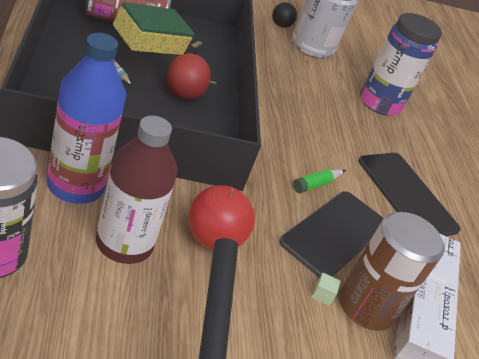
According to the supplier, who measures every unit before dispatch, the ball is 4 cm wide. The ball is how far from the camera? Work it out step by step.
Actual size ~ 4.0 cm (from the question)
Endpoints: (272, 14), (297, 14)
Size in the image = 297 - 272 = 25 px
Focal length ~ 690 px
Depth = focal length * actual size / size in the image = 690 * 4.0 / 25 = 110.4 cm
